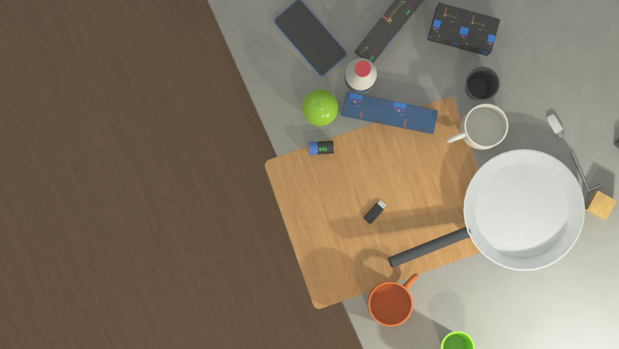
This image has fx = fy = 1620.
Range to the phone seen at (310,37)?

3.24 metres

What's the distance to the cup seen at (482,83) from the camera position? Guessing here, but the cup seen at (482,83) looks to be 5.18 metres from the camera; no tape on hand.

3.24 metres

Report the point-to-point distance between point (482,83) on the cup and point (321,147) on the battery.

0.35 metres

